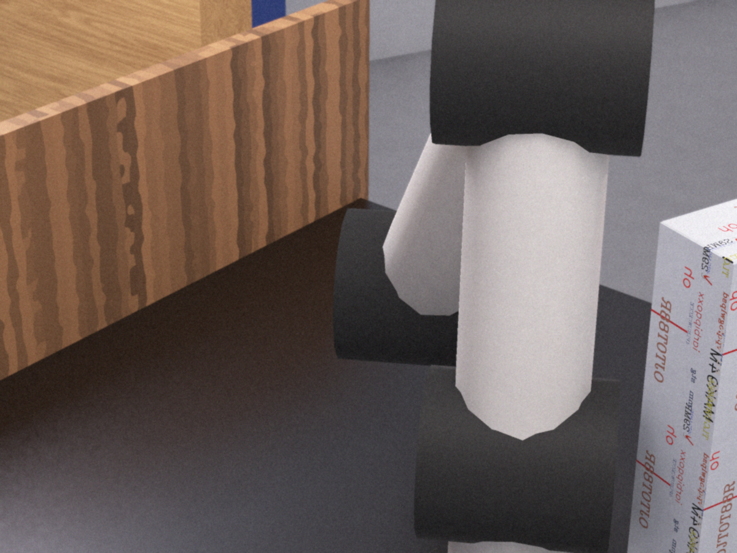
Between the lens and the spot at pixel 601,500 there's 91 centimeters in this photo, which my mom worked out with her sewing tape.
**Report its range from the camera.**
91 centimeters

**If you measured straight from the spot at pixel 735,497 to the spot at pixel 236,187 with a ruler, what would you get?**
64.7 centimeters

